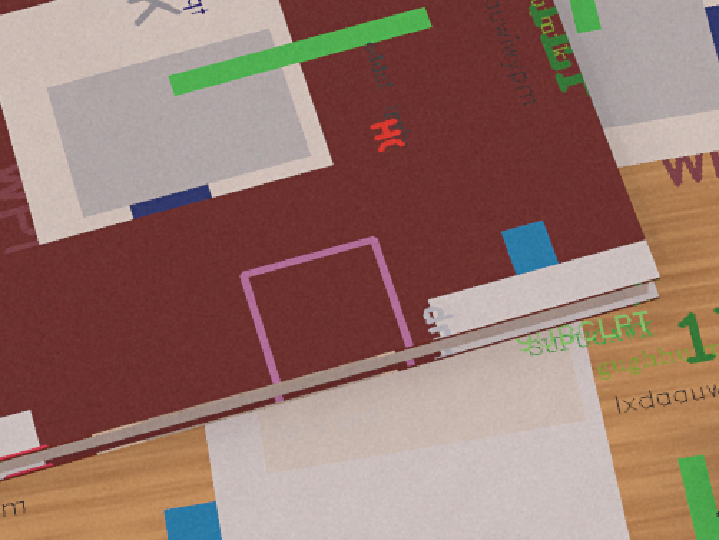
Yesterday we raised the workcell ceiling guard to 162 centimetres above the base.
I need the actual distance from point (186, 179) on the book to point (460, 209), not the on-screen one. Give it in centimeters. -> Around 6 centimetres.
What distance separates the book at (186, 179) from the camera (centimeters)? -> Around 70 centimetres.
